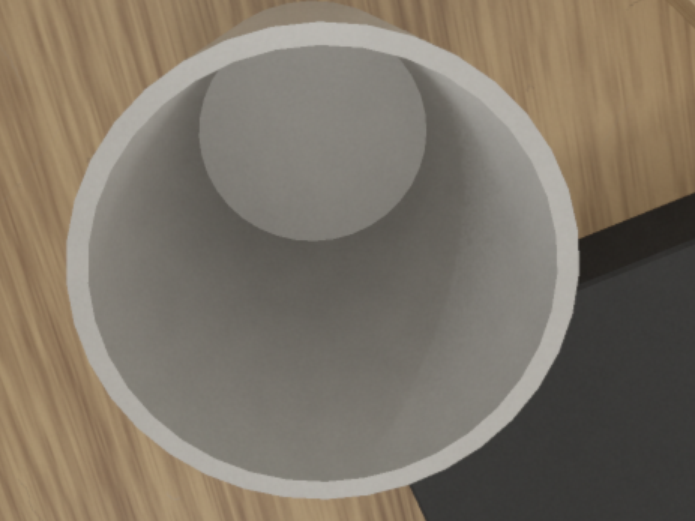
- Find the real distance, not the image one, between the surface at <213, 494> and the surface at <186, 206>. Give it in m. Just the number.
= 0.079
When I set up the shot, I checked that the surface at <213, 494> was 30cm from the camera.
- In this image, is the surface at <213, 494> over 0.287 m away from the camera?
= Yes.
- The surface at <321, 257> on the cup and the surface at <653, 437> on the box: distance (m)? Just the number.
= 0.08
